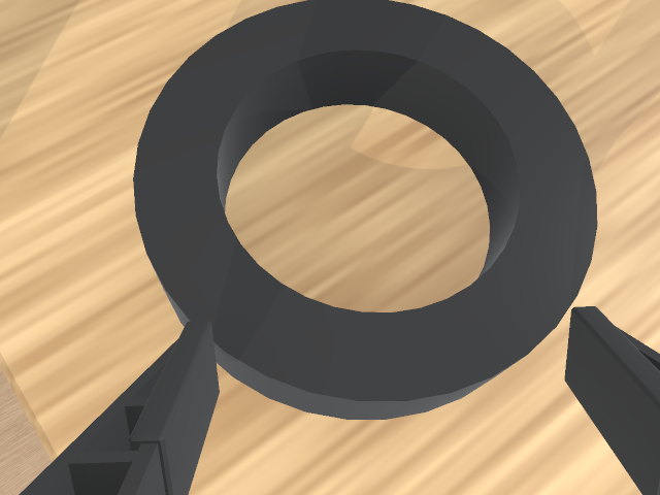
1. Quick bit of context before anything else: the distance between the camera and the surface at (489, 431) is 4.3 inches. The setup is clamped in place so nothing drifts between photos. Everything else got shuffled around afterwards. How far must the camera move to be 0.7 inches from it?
Going by the figure you gave, it's 3.6 inches.
